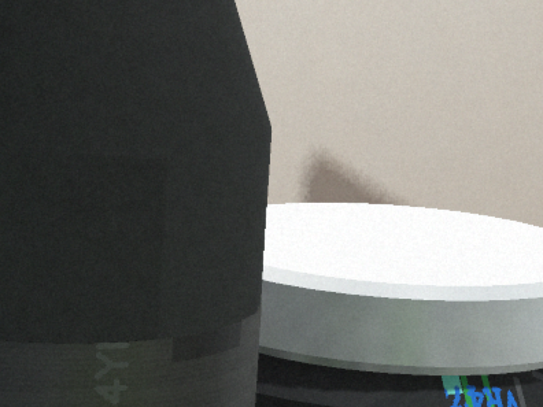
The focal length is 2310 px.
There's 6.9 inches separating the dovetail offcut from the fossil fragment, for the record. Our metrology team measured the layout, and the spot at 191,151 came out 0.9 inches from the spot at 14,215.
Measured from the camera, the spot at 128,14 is 10.8 inches away.
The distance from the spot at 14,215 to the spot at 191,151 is 0.9 inches.
